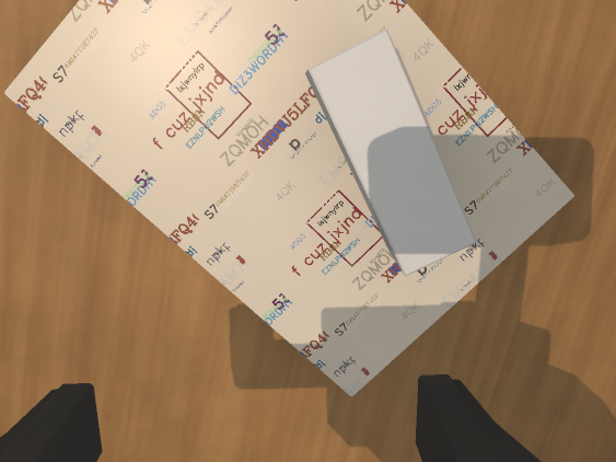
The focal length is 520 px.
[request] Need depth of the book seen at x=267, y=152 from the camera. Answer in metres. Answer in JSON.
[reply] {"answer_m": 0.21}
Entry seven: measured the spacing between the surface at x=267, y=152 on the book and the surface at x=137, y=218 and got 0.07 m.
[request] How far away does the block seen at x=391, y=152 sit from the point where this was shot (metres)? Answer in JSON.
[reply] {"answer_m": 0.19}
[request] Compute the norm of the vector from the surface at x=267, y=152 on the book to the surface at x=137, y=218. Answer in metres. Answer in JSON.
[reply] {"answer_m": 0.07}
